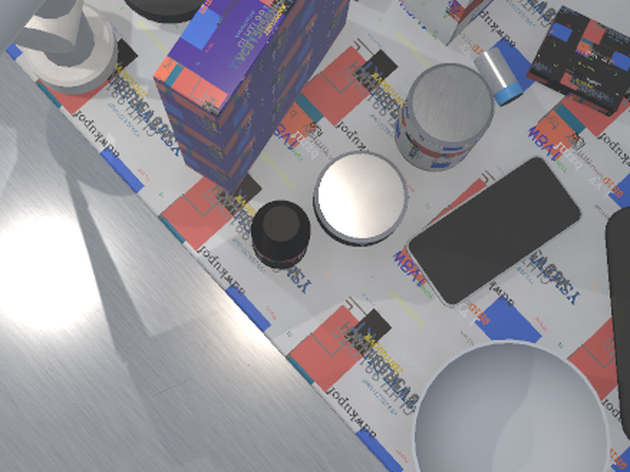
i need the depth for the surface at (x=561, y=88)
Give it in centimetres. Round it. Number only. 104
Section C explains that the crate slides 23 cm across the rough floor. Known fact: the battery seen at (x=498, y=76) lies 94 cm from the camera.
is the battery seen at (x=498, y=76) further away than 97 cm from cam no
